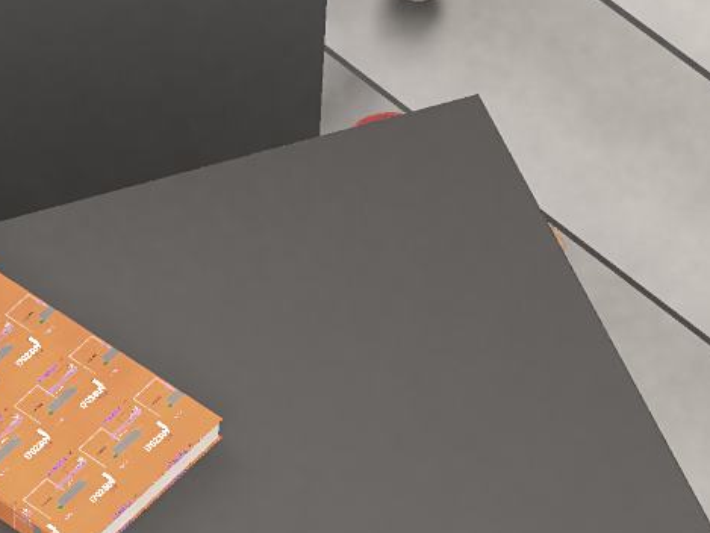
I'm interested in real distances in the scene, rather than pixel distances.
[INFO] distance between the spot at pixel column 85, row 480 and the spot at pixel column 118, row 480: 0.02 m
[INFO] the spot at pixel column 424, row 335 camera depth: 3.87 m
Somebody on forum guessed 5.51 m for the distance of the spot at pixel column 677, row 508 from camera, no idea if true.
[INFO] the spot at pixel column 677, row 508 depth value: 3.78 m
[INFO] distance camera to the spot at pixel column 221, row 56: 4.37 m
